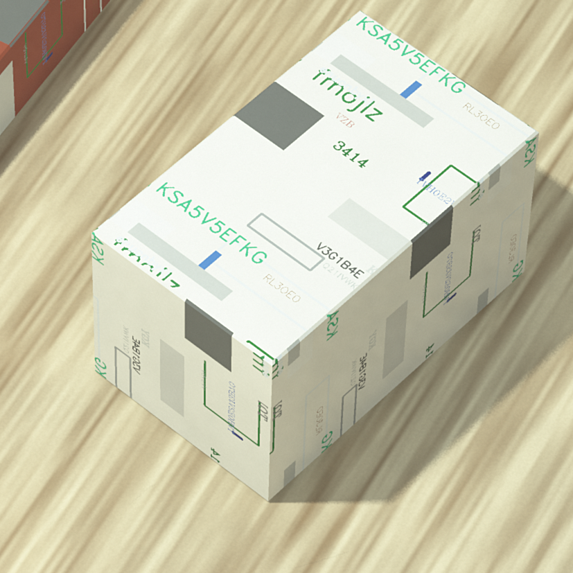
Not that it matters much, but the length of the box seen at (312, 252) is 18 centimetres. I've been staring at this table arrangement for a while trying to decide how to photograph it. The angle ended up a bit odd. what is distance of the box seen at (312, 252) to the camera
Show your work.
Physical size = 18.0 cm, as given
Edges: (139, 403), (483, 95)
Size in pixels = √((483 - 139)² + (403 - 95)²) = 462 px
Focal length ≈ 4140 px
Depth = focal length × physical size / size in pixels = 4140 × 18.0 / 462 = 161.3 cm
